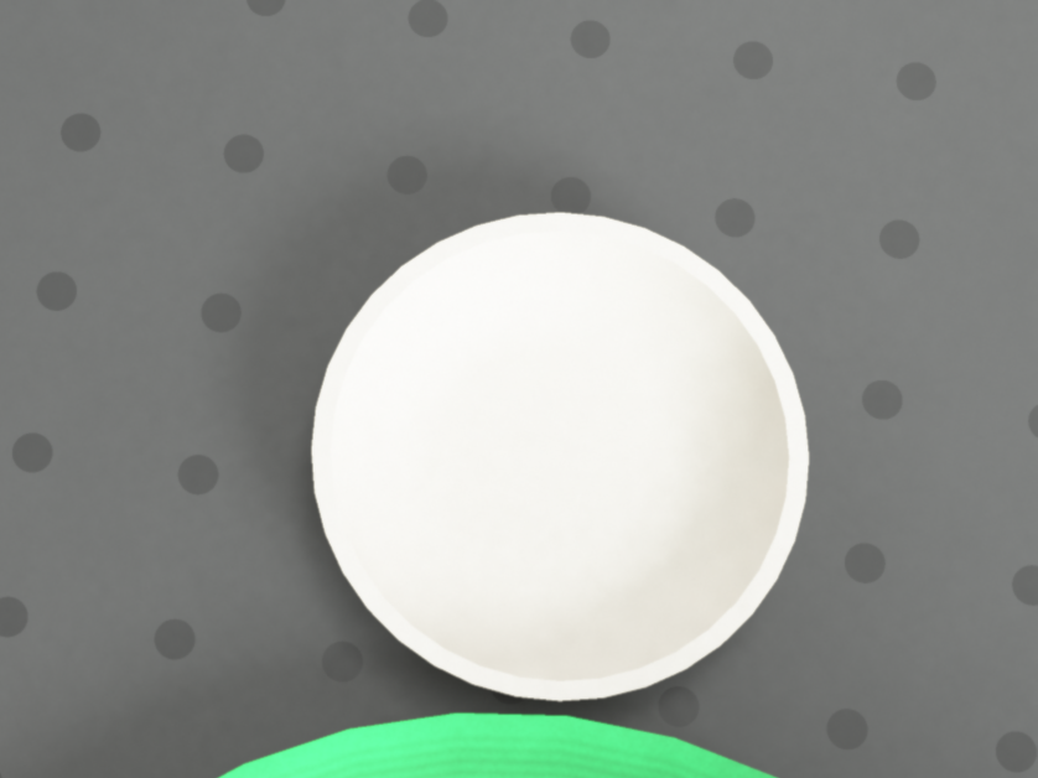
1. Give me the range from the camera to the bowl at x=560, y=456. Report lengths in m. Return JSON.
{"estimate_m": 0.509}
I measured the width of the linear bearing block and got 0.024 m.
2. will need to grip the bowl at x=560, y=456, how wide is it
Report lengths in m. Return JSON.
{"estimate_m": 0.078}
